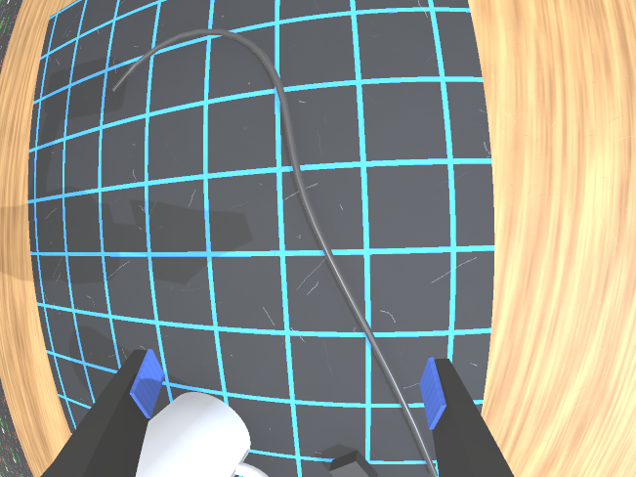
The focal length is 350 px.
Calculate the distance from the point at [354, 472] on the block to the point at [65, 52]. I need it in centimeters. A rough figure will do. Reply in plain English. It's about 43cm.
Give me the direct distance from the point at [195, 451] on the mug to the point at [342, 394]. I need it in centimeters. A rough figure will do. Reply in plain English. Estimated: 10cm.
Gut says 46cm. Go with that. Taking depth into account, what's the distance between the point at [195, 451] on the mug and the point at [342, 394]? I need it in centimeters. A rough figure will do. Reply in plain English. That's roughly 10cm.
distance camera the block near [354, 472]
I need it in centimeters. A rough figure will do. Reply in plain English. Approximately 20cm.
